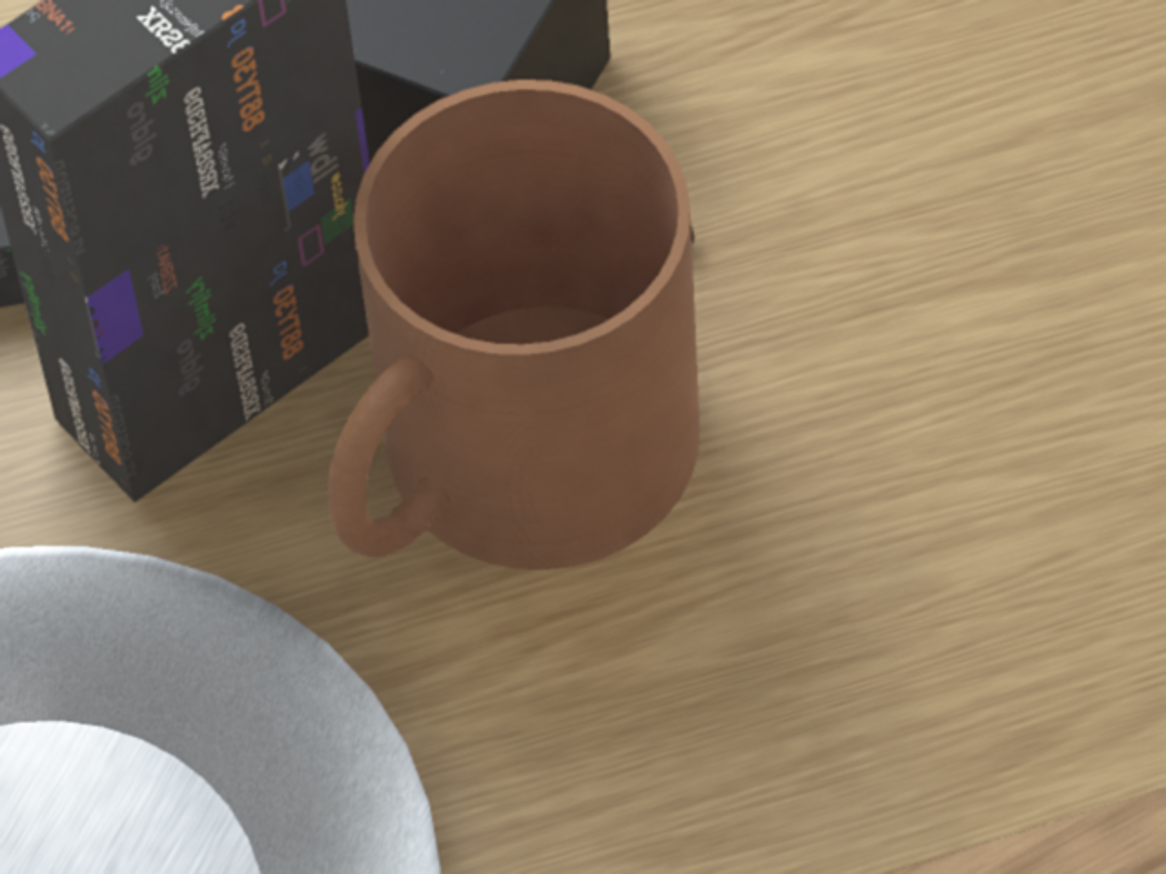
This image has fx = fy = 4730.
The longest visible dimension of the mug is 14 centimetres.
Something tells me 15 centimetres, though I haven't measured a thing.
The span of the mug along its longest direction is 14 centimetres.
